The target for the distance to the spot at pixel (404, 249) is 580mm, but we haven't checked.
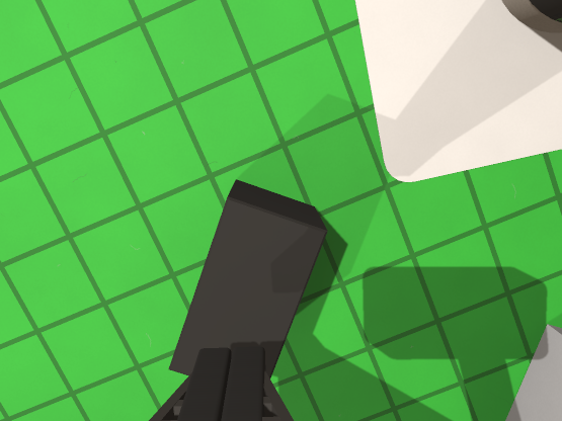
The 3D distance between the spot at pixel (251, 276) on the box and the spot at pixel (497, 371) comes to 134mm.
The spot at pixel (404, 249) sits 200mm from the camera.
